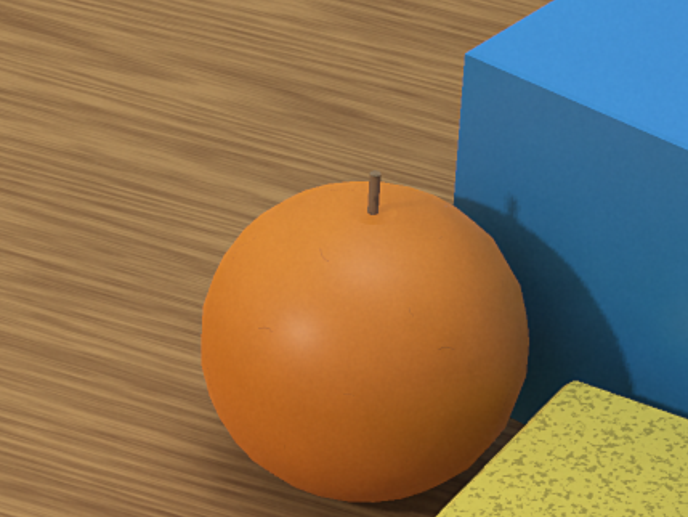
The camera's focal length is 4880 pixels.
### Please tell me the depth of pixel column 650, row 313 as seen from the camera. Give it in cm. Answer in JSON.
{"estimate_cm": 110.9}

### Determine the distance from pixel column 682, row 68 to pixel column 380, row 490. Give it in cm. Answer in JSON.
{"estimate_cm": 11.8}

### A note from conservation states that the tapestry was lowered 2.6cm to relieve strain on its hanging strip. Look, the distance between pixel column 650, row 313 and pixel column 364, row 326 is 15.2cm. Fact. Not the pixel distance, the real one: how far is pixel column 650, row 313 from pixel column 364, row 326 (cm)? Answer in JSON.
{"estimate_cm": 15.2}

